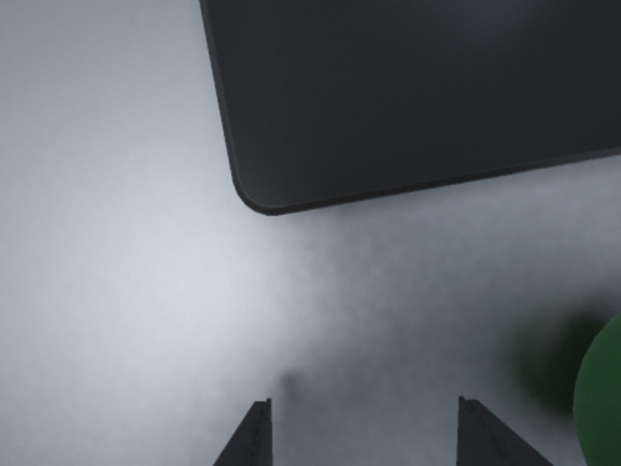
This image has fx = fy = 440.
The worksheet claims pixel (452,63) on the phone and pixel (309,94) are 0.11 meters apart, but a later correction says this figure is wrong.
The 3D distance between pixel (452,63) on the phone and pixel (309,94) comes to 0.04 meters.
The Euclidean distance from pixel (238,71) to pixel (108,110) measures 0.04 meters.
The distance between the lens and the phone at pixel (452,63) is 0.11 meters.
